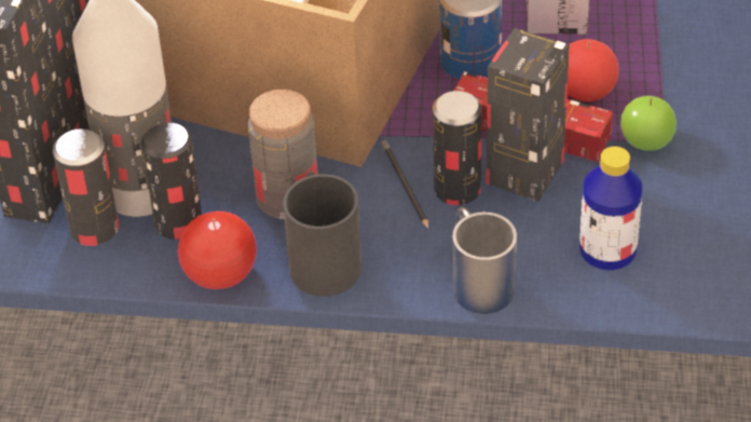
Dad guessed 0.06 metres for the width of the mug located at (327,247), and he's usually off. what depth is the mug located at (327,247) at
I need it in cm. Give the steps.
Actual size ≈ 7.6 cm
Opposite edges: (286, 235), (359, 231)
Apparent size = sqrt((359 - 286)^2 + (235 - 231)^2) = 73 px
Focal length ≈ 1790 px
Distance from the camera = focal length * actual size / apparent size = 1790 * 7.6 / 73 = 186.4 cm
